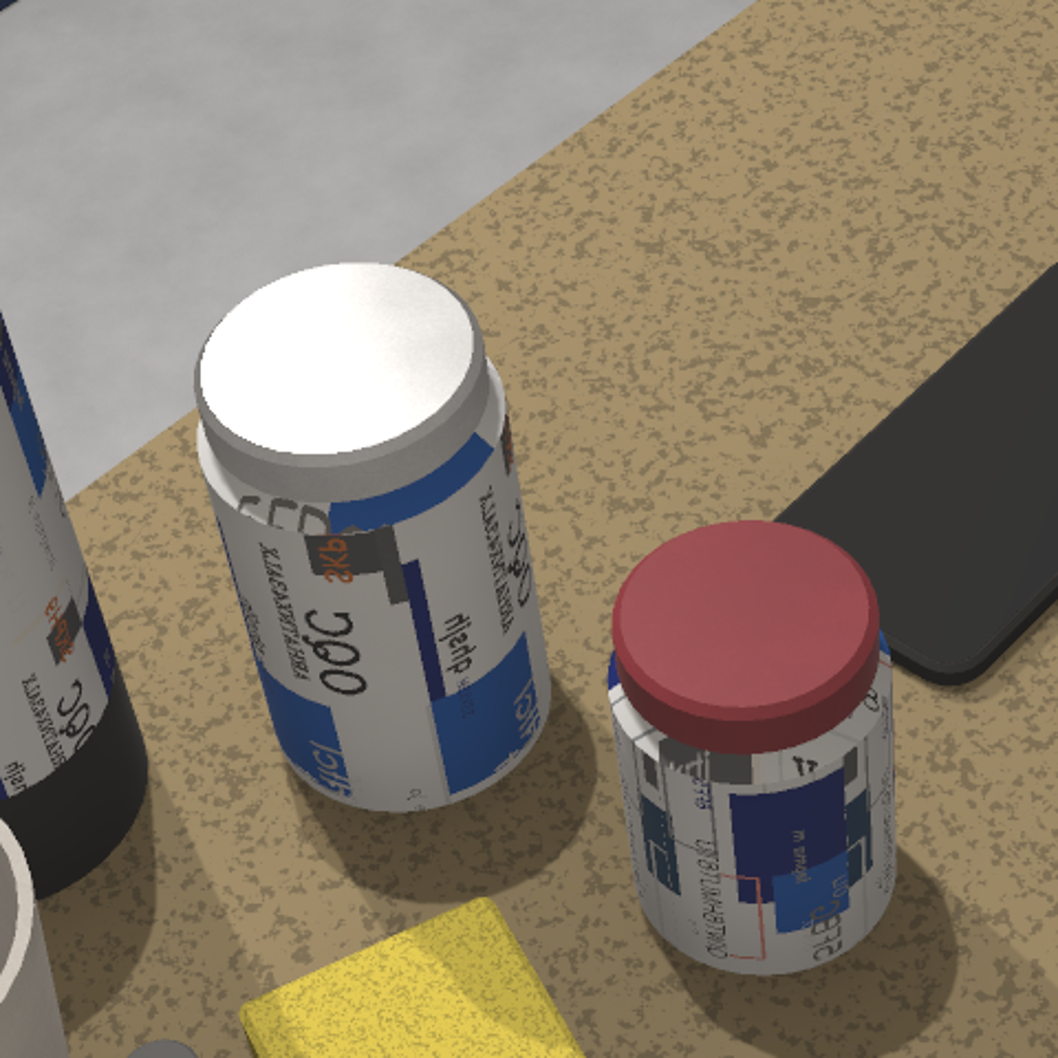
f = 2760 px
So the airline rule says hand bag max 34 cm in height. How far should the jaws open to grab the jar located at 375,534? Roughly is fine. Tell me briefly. About 7 cm.
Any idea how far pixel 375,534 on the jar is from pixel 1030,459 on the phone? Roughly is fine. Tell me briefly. 21 cm or so.
